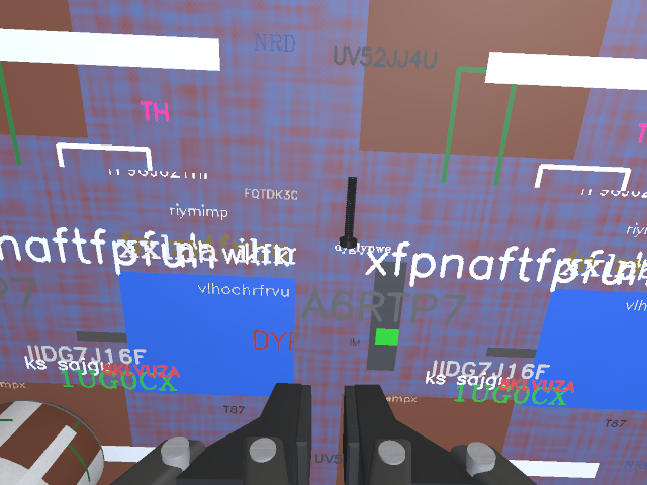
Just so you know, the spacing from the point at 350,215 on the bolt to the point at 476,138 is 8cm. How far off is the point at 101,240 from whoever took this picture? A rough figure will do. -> It's 23cm away.
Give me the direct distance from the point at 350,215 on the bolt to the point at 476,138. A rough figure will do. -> You said it's 8cm.
